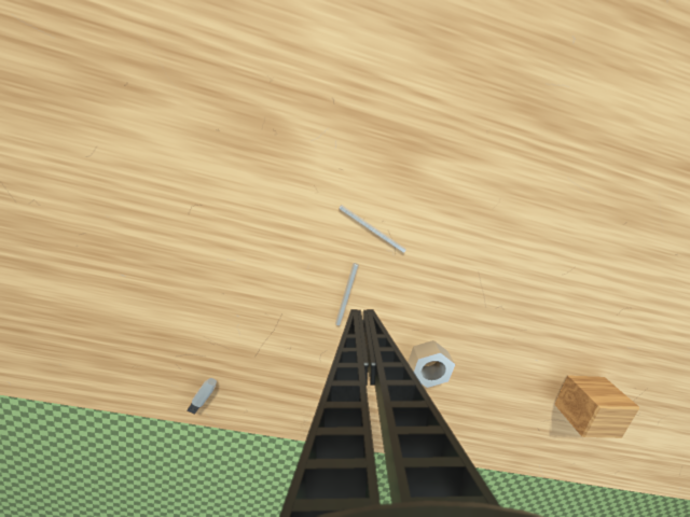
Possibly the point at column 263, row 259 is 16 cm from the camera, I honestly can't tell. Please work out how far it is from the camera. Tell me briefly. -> About 21.9 cm.
